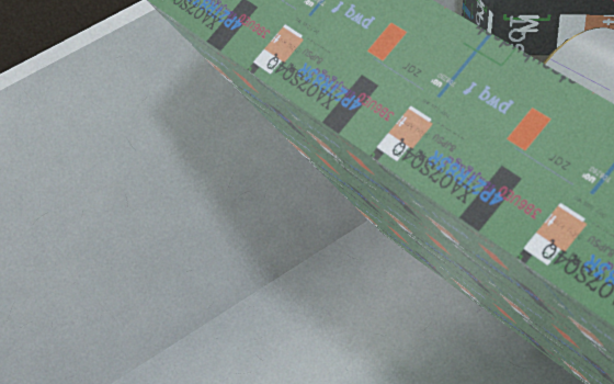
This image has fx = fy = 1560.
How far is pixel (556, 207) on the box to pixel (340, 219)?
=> 36 centimeters
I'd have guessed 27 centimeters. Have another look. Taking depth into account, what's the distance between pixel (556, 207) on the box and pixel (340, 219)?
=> 36 centimeters
